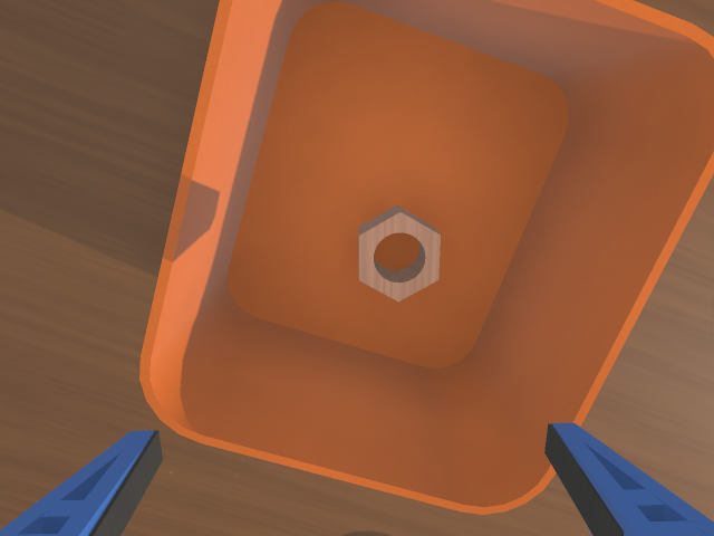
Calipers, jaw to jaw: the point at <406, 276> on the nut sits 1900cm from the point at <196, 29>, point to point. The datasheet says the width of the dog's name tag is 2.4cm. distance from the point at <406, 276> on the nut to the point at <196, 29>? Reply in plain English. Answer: I think there's been a mix-up: it looks like 10.2cm, not 1900cm.
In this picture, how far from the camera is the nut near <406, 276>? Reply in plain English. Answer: I'd estimate 16.1cm.
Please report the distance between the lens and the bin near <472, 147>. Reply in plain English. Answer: 15.8cm from the camera.
